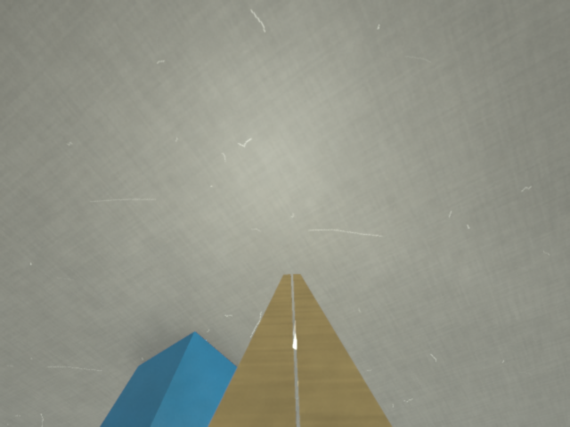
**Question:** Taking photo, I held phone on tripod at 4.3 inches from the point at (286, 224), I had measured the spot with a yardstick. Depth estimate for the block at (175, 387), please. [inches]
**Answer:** 4.2 inches

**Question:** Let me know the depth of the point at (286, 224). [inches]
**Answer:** 4.3 inches

